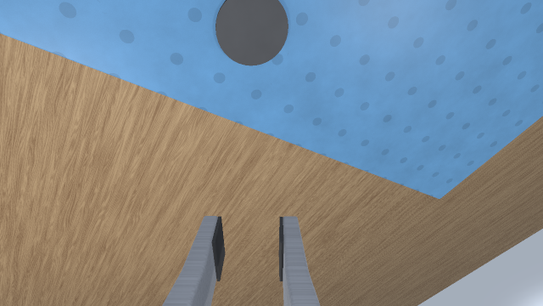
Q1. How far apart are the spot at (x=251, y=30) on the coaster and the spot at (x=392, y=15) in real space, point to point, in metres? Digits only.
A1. 0.191

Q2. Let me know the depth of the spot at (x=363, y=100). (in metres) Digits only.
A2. 0.463

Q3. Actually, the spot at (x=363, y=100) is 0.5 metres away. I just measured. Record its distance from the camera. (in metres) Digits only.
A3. 0.5

